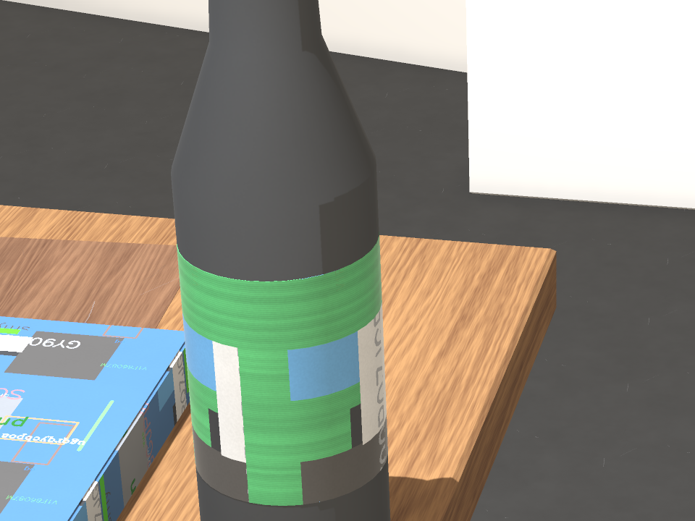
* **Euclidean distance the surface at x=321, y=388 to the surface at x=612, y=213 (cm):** 244
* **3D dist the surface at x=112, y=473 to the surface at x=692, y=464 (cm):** 179
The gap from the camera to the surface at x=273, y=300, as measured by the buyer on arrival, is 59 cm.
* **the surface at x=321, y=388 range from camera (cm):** 60
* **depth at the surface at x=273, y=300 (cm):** 59
